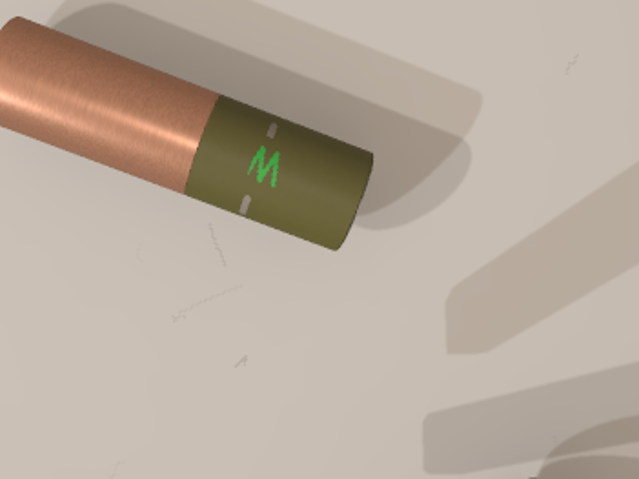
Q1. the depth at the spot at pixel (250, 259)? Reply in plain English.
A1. 5.1 inches.

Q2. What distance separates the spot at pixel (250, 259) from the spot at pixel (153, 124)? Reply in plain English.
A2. Close to 1.1 inches.

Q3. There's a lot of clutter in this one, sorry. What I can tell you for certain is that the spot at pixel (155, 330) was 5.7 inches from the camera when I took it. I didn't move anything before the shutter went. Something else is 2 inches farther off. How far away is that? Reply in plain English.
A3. That would be 7.7 inches.

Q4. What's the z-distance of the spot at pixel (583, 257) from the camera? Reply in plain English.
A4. It's 5.6 inches away.

